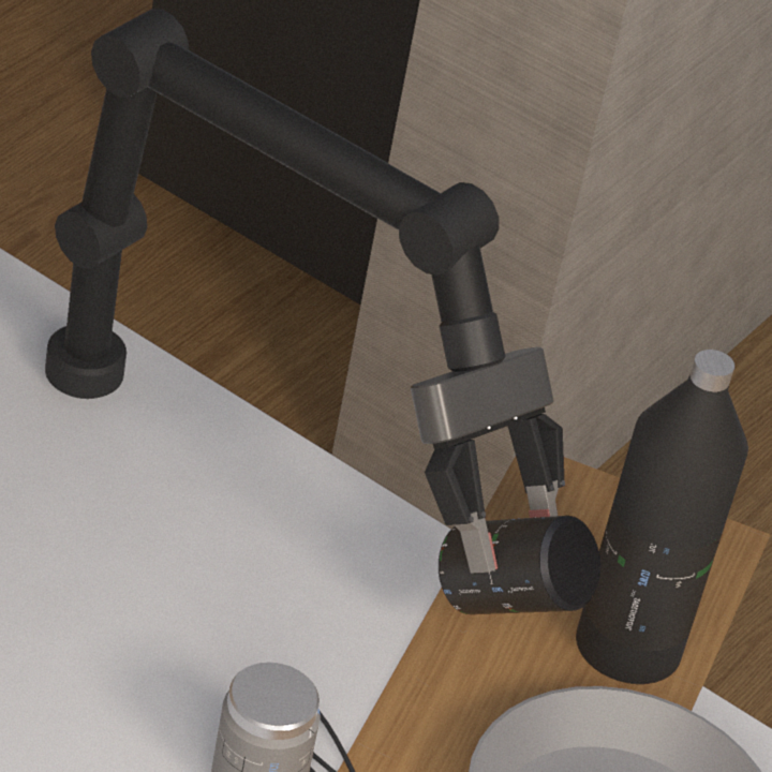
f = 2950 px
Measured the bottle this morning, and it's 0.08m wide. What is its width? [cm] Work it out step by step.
Actual span = 8.0 cm (given)
Answer: 8.0 cm
